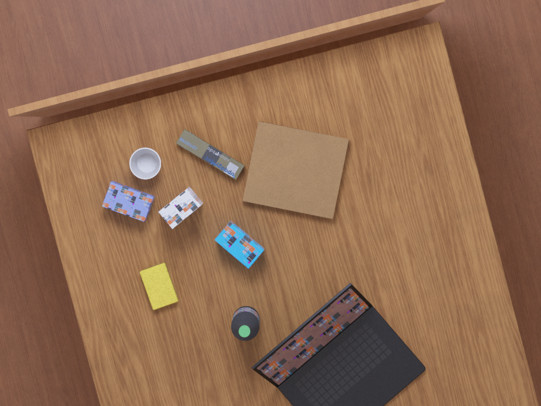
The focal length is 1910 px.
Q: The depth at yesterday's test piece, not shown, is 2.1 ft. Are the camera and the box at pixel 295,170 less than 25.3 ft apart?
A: Yep.
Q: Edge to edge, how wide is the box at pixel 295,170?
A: ~0.8 ft.
